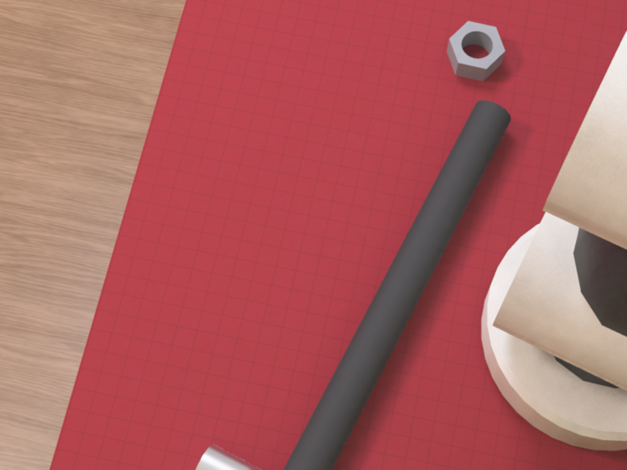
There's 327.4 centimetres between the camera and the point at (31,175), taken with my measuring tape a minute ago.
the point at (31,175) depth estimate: 327.4 centimetres
